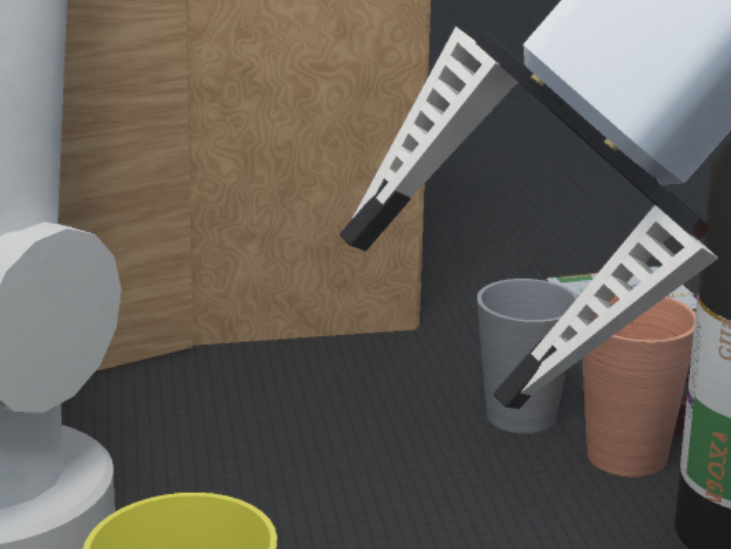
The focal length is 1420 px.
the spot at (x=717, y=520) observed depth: 825mm
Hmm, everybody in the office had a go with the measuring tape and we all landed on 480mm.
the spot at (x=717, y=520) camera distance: 480mm
